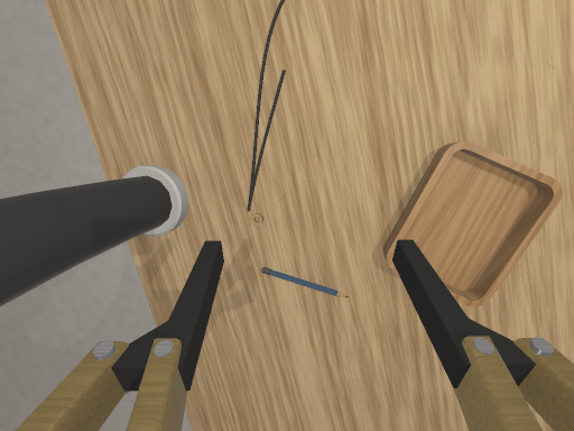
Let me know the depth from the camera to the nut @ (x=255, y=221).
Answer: Around 0.357 meters.
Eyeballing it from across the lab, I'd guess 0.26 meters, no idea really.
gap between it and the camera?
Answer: Around 0.357 meters.
